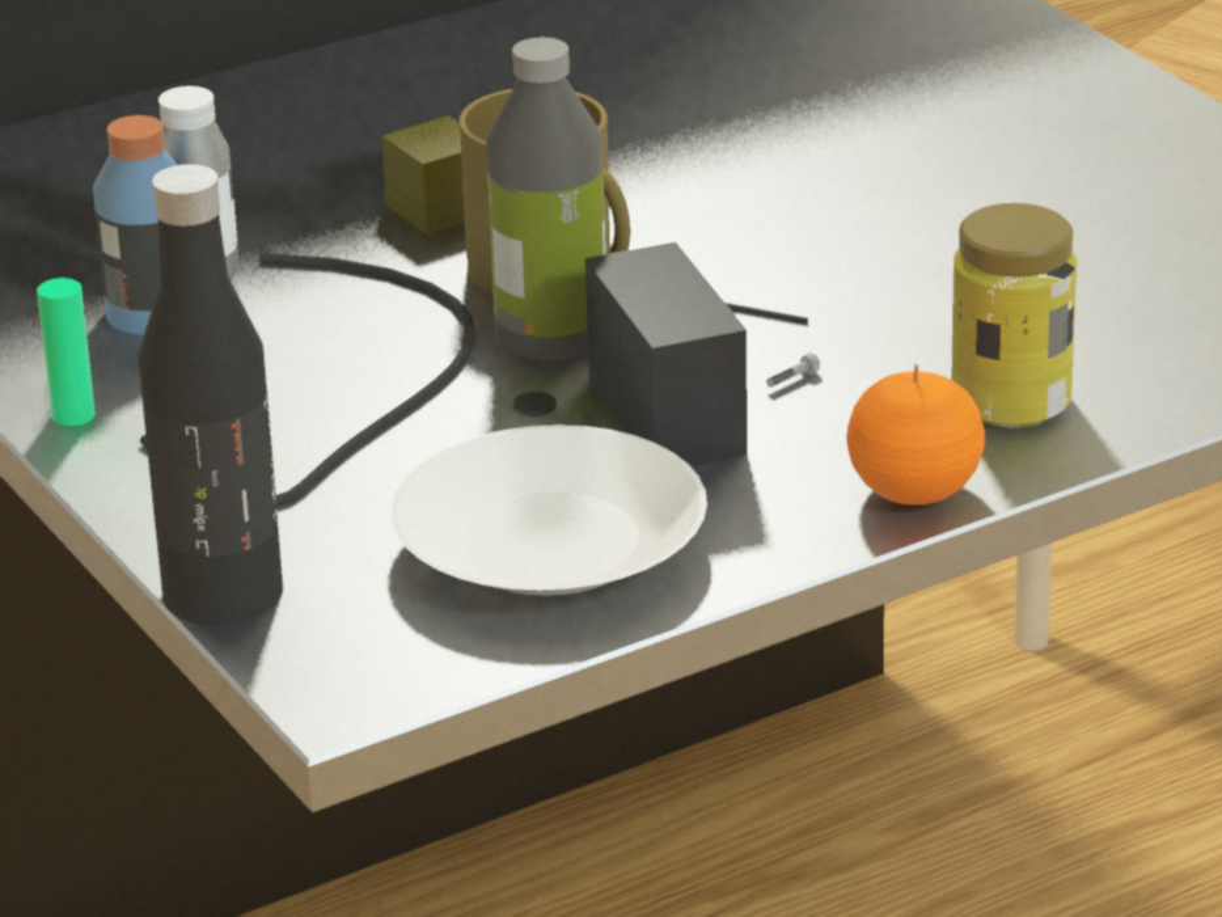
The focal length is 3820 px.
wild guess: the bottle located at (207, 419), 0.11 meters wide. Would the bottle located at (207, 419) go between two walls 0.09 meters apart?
Yes.

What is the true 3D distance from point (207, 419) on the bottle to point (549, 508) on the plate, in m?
0.22

